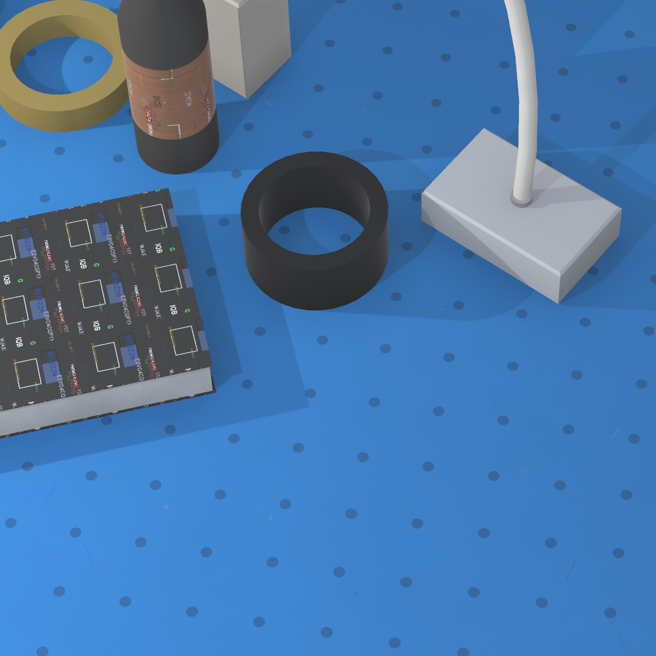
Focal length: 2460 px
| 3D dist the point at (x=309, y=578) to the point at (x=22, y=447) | 0.22 m |
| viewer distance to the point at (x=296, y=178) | 1.71 m |
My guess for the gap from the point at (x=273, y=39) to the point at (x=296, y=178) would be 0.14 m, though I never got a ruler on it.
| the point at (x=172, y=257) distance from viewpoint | 1.68 m |
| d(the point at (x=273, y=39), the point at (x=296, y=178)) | 0.13 m |
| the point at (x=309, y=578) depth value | 1.57 m |
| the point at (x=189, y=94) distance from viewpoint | 1.69 m |
